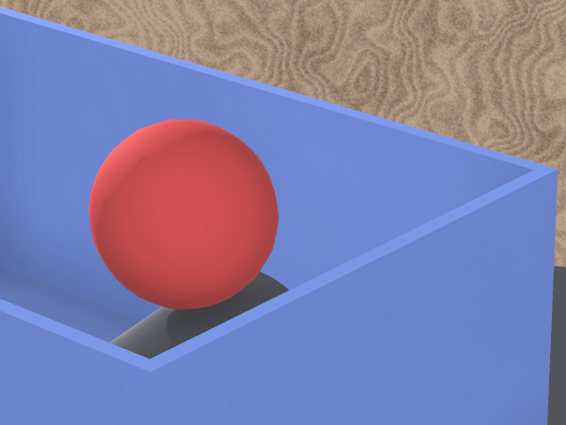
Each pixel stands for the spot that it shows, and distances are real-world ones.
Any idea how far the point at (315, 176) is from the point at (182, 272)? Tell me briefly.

Roughly 11 cm in a straight line.

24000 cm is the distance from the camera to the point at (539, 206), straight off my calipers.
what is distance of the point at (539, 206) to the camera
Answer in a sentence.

It looks closer to 79 cm, so I'd double-check that 24000 cm.

